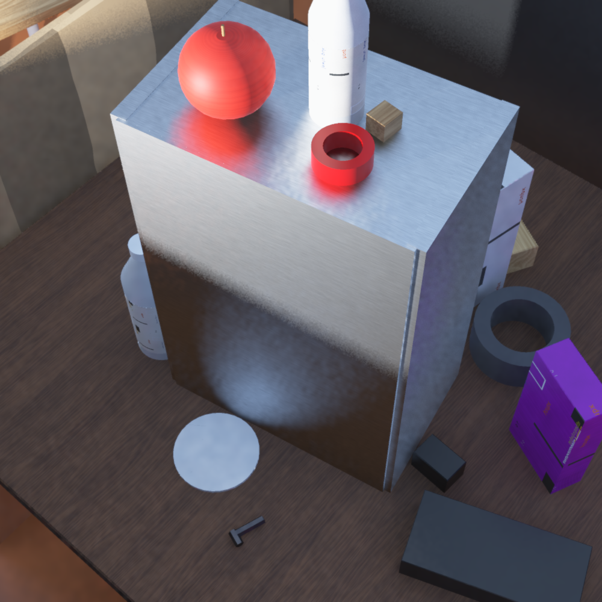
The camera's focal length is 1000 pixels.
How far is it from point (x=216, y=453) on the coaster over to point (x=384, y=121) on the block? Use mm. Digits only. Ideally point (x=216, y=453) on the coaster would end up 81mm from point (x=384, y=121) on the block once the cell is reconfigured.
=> 497
